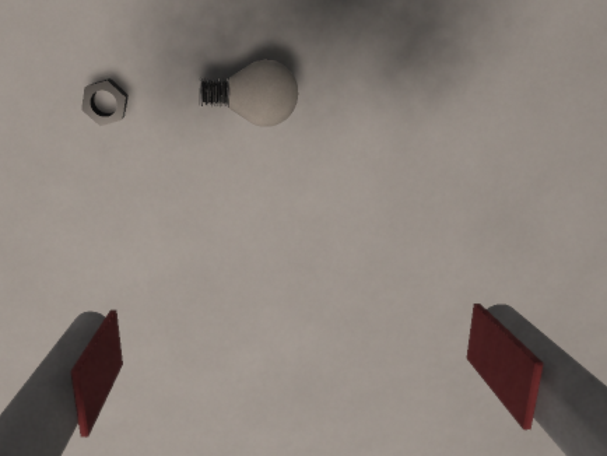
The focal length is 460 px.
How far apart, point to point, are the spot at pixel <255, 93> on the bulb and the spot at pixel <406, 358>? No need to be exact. roughly 0.22 metres
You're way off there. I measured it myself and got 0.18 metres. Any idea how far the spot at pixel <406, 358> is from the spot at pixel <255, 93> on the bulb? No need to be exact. 0.18 metres
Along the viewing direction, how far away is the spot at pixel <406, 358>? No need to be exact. roughly 0.27 metres
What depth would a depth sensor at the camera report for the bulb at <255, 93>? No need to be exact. roughly 0.17 metres
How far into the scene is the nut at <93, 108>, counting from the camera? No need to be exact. roughly 0.18 metres
